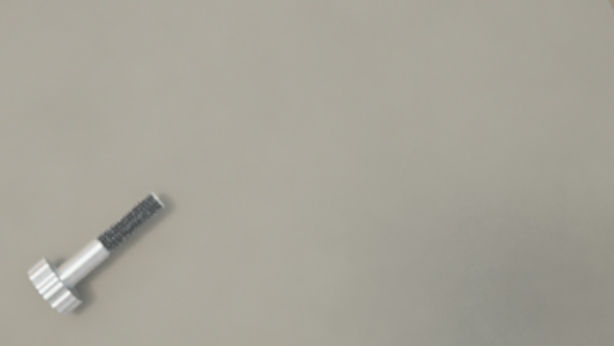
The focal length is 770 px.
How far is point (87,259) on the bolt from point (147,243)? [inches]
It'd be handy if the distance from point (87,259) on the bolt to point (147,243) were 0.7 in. 0.9
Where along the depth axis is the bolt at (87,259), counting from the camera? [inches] 9.4
